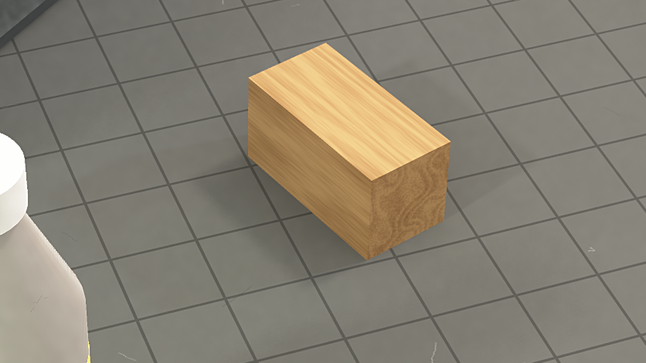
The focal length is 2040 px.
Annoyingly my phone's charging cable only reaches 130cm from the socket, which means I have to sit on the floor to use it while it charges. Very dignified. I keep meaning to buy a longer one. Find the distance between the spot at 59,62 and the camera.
Close to 82.5cm.
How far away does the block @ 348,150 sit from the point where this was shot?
It's 72.8cm away.
